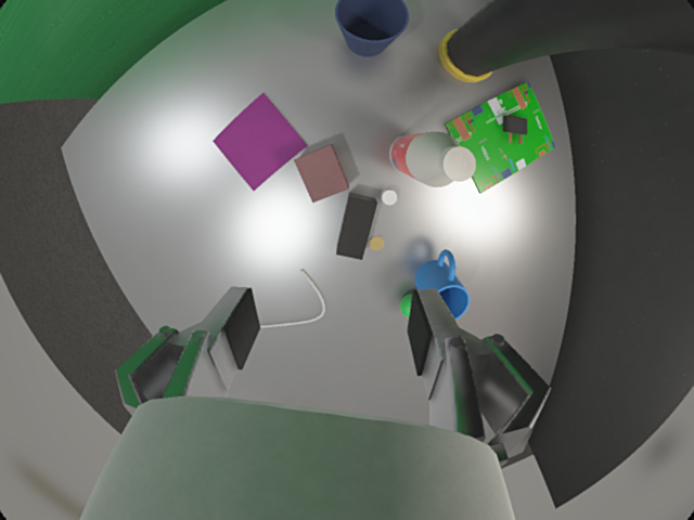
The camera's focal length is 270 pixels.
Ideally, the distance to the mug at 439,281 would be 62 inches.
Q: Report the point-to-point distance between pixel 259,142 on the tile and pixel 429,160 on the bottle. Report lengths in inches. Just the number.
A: 10.2
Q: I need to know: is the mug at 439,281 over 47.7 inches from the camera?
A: Nope.
